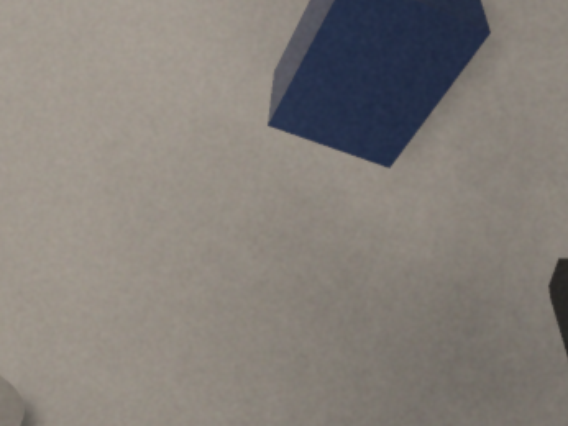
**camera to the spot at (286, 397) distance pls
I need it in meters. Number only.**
0.289

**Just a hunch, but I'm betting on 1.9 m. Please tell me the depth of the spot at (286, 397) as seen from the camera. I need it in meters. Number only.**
0.289

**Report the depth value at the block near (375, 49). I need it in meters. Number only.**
0.132

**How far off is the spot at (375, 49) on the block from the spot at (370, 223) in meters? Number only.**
0.08

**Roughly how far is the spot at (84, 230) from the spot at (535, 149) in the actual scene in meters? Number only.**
0.137

